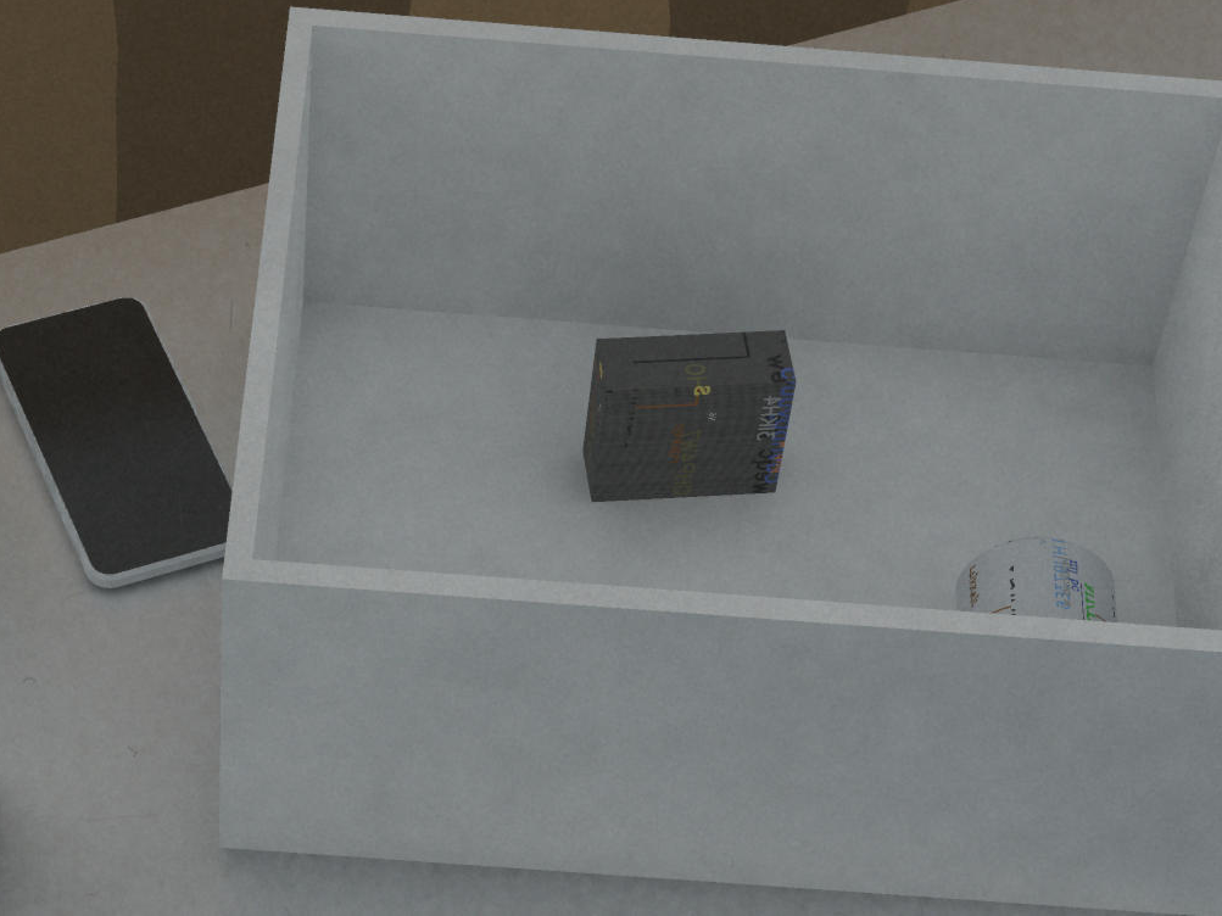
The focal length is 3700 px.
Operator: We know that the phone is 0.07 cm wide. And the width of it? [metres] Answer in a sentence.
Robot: 0.07 cm can't be right. It looks like about 0.07 meters.
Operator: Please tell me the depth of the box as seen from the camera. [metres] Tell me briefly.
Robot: Roughly 1.54 meters from the viewpoint.
